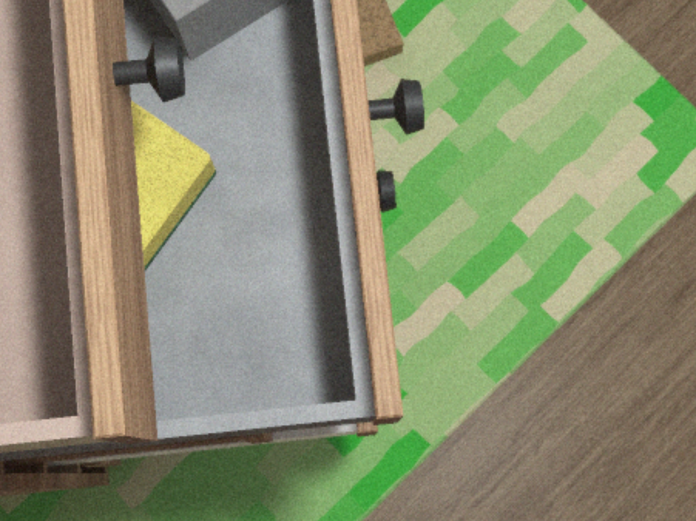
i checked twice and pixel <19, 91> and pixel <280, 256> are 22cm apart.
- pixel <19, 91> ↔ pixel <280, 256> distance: 22cm.
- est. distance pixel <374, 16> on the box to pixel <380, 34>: 2.1cm.
